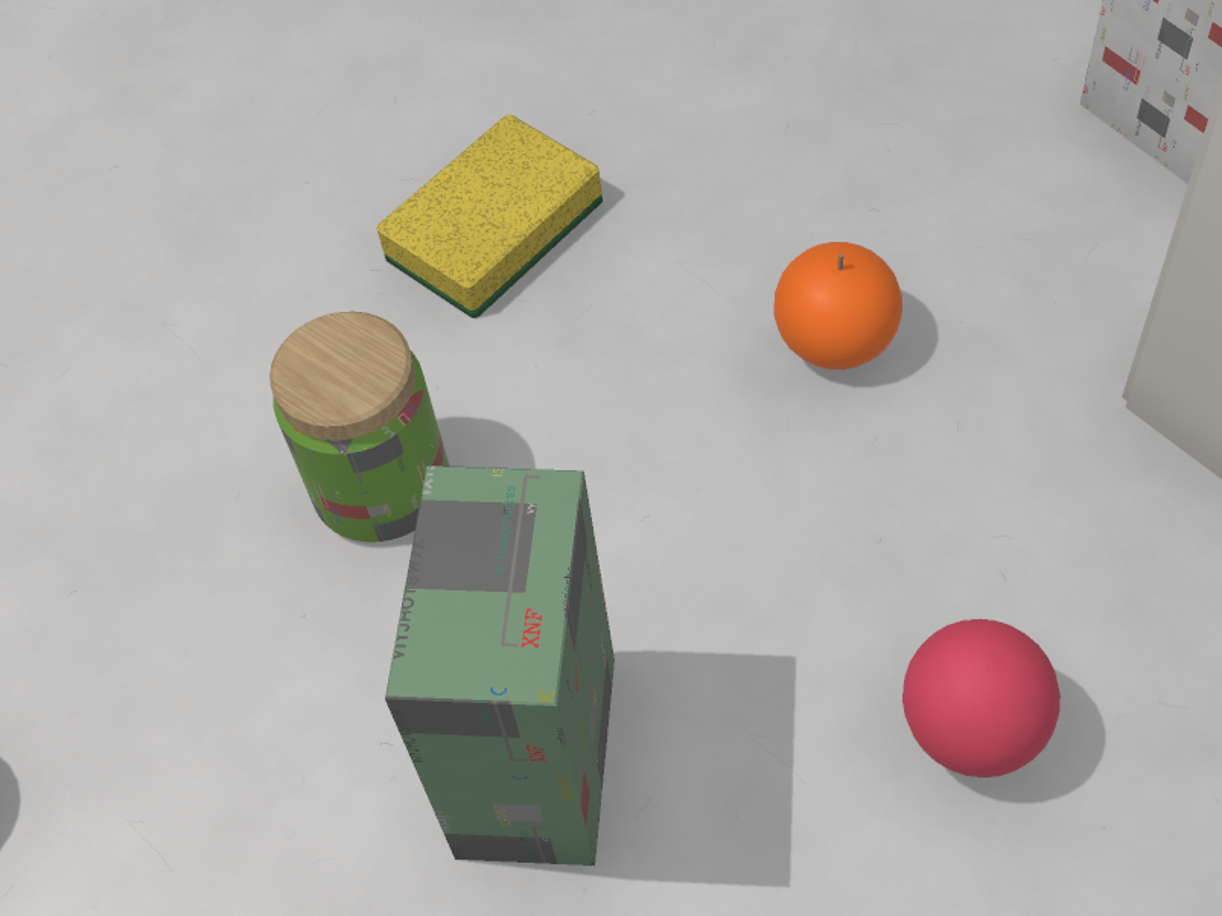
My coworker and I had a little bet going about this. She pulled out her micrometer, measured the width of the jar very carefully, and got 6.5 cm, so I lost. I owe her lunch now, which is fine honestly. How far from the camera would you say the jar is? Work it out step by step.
Physical size ~ 6.5 cm (your figure)
Edges: (290, 450), (431, 403)
Size in pixels = sqrt((431 - 290)**2 + (450 - 403)**2) = 149 px
Focal length ~ 1670 px
Distance from the camera = focal length * physical size / size in pixels = 1670 * 6.5 / 149 = 72.9 cm
